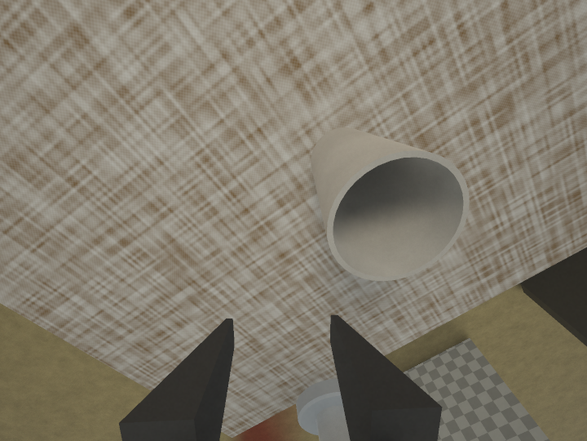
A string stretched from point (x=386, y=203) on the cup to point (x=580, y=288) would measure 1.529 meters.
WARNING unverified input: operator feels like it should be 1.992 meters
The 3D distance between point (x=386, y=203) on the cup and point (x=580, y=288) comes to 1.529 meters.
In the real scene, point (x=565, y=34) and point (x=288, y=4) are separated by 0.203 meters, point to point.
